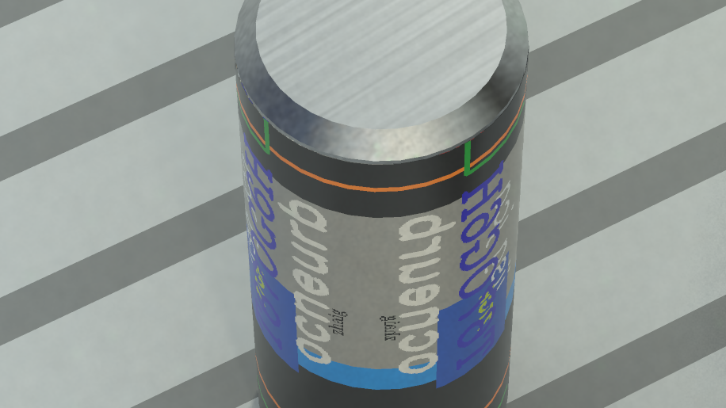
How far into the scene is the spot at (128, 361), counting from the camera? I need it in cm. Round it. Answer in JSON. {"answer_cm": 68}
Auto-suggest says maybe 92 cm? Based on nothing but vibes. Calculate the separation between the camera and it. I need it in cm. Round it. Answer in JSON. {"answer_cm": 68}
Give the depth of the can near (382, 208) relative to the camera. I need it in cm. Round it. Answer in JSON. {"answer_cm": 56}
